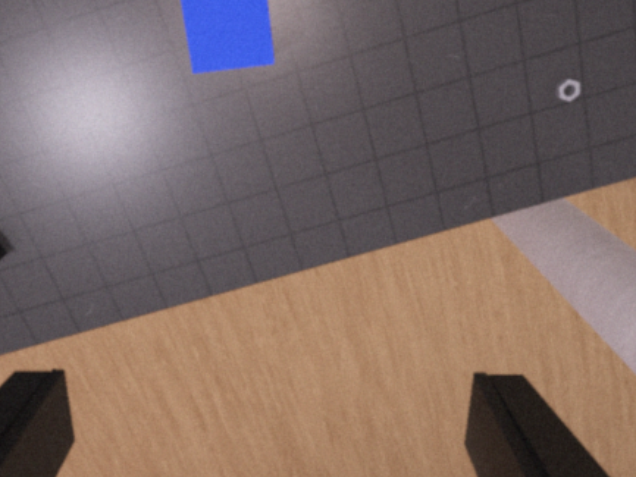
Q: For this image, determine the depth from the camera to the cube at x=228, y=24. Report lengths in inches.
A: 14.1 inches
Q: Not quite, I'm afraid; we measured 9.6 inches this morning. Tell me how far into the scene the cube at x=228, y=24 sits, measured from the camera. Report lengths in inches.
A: 9.6 inches
